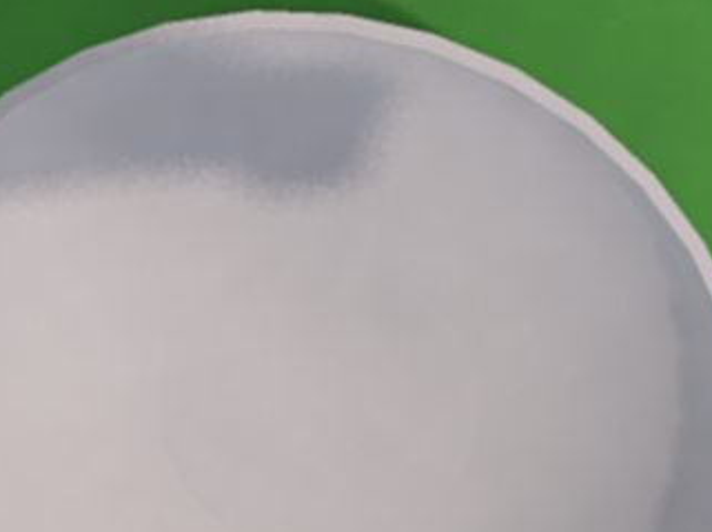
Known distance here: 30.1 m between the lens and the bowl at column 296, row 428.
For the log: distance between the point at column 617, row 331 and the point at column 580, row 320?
1 cm
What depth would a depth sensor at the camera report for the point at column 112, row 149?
27.1 cm
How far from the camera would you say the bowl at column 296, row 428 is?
About 30.1 cm, going by the photo. Is 30.1 m a typo?
